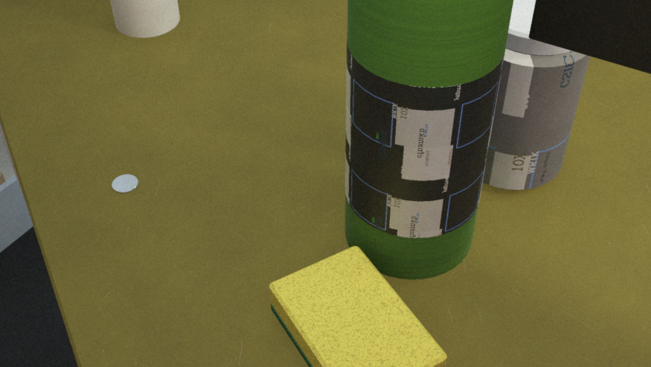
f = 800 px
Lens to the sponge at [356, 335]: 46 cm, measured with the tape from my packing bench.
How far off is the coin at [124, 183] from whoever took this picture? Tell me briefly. It's 58.6 cm away.
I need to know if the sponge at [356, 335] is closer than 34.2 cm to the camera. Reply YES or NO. NO.
